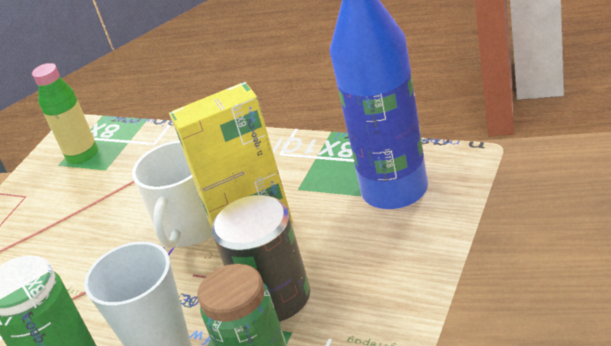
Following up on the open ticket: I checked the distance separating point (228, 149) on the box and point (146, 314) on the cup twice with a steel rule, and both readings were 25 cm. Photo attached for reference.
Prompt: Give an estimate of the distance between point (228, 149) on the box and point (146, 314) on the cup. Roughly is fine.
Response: I get 25 cm.

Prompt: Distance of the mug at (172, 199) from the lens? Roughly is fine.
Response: The camera is 121 cm from the mug at (172, 199).

